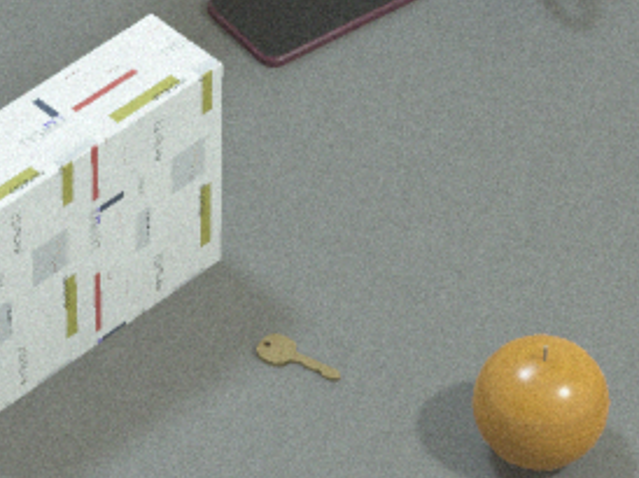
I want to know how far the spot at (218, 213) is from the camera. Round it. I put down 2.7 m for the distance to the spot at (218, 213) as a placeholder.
2.2 m

